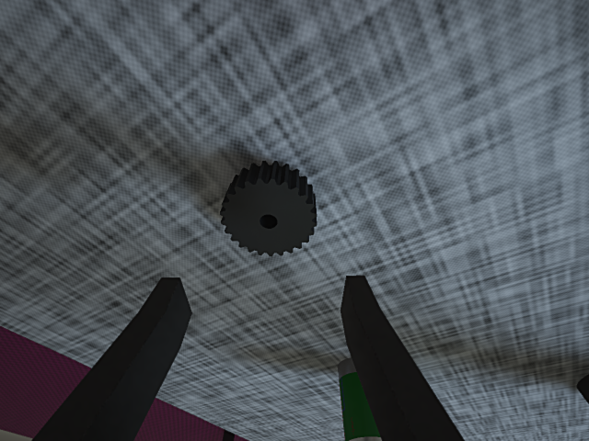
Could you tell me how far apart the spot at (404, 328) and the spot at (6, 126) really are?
31.5 cm

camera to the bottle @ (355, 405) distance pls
25.2 cm

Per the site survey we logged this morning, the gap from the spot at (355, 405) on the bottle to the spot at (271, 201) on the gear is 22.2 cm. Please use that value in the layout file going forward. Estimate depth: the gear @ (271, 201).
14.5 cm

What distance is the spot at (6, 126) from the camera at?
14.5 cm

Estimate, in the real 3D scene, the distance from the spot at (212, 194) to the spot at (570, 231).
23.5 cm

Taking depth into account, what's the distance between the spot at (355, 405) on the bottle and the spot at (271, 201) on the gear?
22.2 cm

